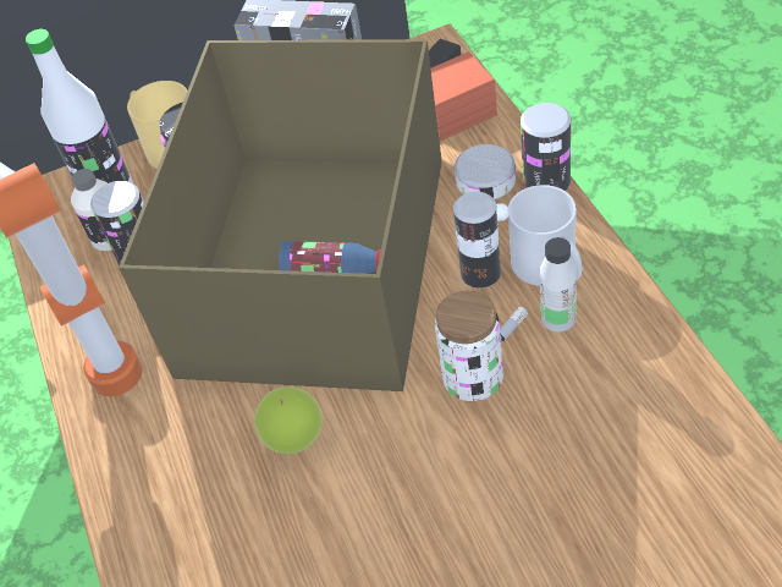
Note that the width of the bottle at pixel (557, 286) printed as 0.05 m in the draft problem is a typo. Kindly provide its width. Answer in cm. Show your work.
Distance ≈ 131.4 cm
Edges: (540, 284), (576, 284)
Size in the image = 576 − 540 = 36 px
Focal length ≈ 1100 px
Physical size = distance × size in the image / focal length = 131.4 × 36 / 1100 = 4.3 cm
